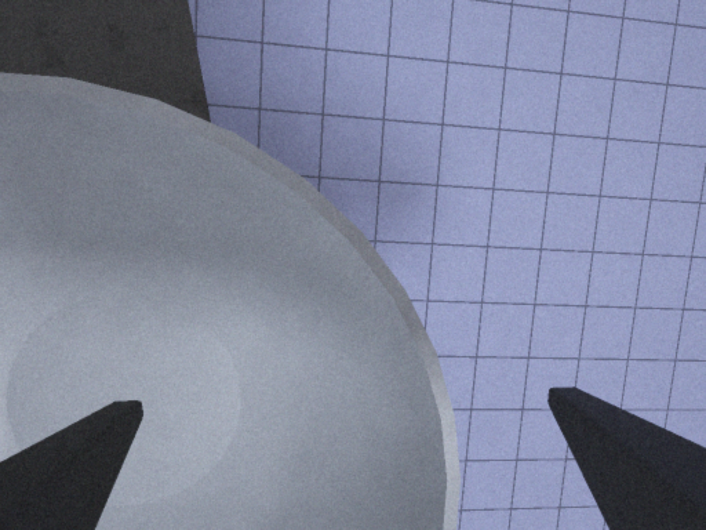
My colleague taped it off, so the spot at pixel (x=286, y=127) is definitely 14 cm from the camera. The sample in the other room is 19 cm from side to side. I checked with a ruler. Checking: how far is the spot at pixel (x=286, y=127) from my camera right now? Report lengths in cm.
14
